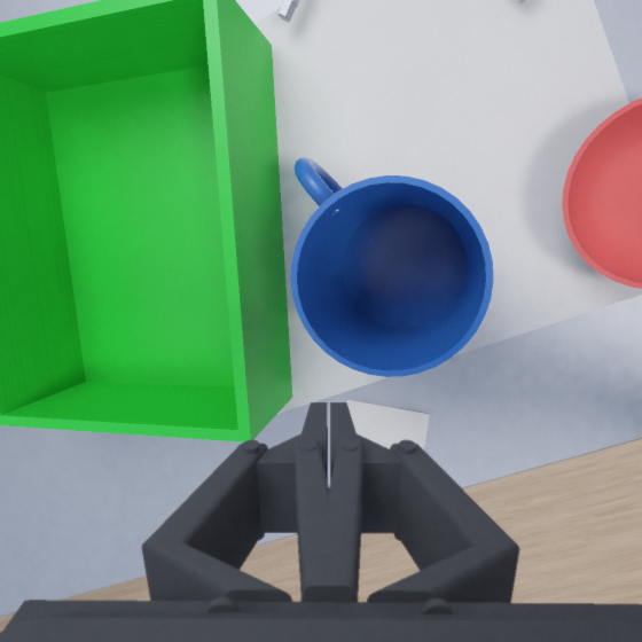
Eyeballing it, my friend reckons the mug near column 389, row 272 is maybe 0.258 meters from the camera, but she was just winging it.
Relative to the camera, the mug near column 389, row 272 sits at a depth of 0.303 meters.
